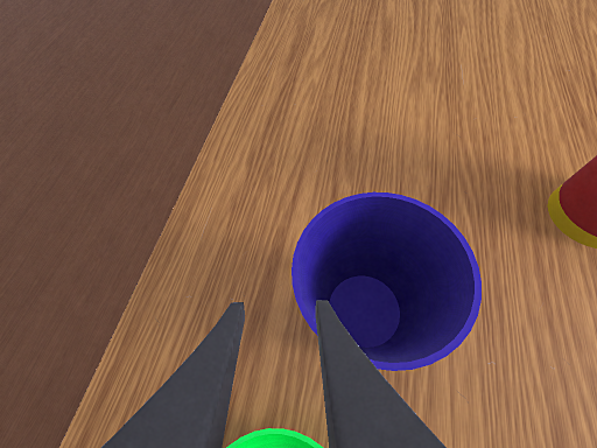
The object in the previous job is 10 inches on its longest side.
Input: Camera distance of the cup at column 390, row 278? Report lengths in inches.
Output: 8.9
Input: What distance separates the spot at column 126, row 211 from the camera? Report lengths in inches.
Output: 51.4
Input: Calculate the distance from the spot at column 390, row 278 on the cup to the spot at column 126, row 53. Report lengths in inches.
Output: 95.2
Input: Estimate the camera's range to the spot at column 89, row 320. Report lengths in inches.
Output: 42.8
